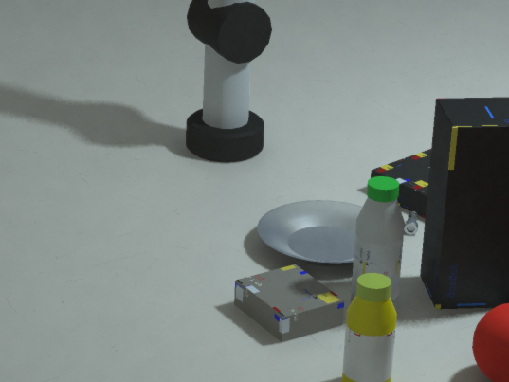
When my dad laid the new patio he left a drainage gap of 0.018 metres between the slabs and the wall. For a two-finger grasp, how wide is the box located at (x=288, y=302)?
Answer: 0.08 metres
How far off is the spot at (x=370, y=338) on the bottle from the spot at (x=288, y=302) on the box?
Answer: 0.14 metres
